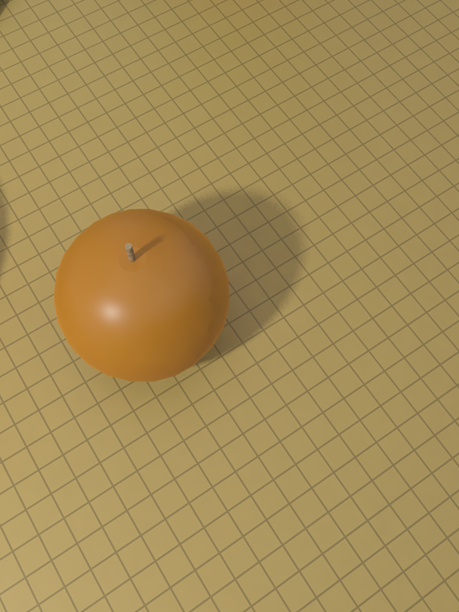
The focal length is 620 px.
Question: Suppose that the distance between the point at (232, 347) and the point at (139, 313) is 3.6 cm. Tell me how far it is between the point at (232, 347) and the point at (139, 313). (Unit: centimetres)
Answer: I get 3.6 cm.

